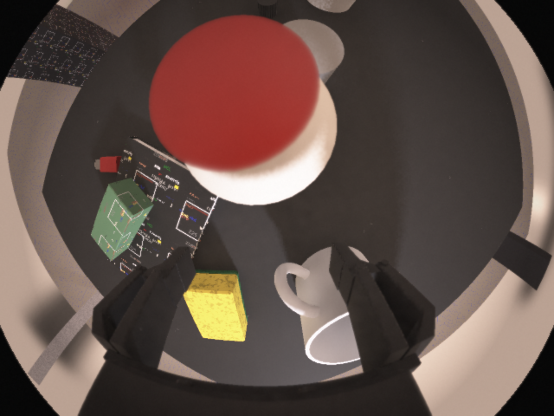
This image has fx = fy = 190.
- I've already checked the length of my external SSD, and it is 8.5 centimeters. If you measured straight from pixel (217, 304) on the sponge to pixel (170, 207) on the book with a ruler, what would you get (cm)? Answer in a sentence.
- As the crow flies, pixel (217, 304) on the sponge to pixel (170, 207) on the book is 10.6 cm.
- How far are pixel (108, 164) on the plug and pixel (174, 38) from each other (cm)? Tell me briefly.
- Straight-line distance, pixel (108, 164) on the plug to pixel (174, 38): 15.6 cm.
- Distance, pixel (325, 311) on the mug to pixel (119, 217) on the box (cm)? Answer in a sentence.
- Between pixel (325, 311) on the mug and pixel (119, 217) on the box, the distance is 18.5 cm.
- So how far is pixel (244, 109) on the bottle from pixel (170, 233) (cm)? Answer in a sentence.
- A string stretched from pixel (244, 109) on the bottle to pixel (170, 233) would measure 17.6 cm.
